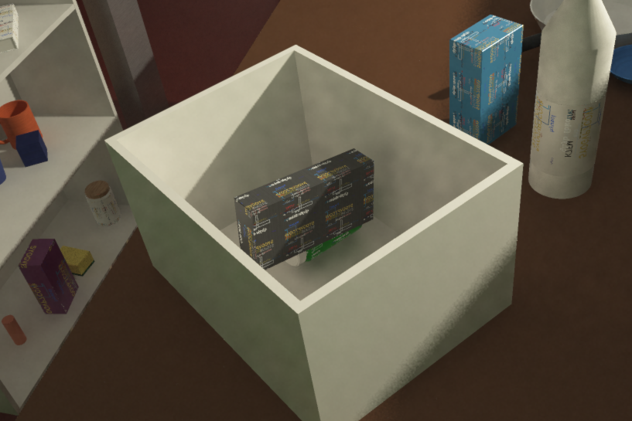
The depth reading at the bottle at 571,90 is 96 centimetres.
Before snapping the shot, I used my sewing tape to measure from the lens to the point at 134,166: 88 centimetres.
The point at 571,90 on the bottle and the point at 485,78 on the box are 17 centimetres apart.
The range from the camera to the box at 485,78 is 110 centimetres.
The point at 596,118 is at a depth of 100 centimetres.
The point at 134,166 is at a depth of 88 centimetres.
